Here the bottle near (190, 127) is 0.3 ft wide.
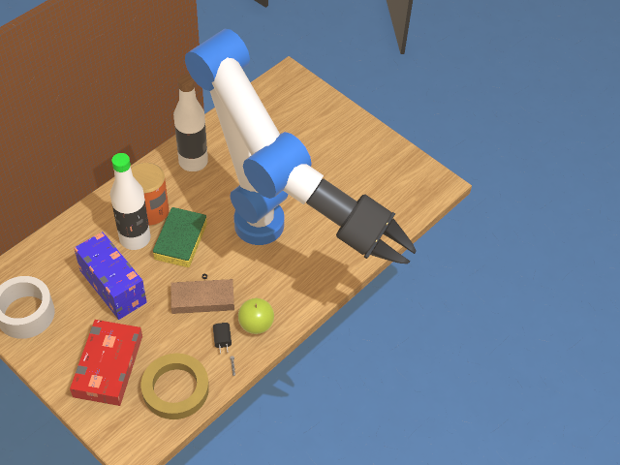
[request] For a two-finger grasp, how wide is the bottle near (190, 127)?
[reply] 0.3 ft.
